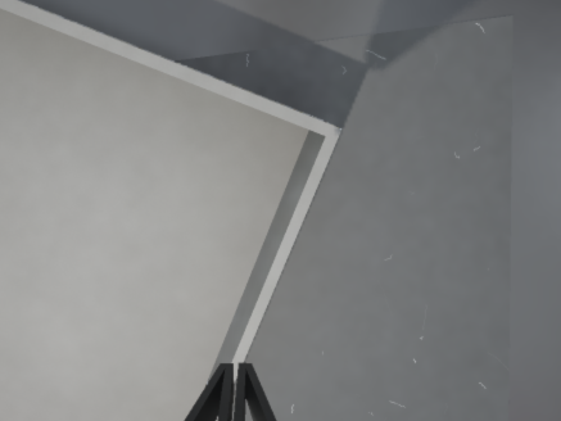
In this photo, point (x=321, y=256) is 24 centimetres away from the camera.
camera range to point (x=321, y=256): 24 centimetres
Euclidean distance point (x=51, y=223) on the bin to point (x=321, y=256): 13.5 centimetres
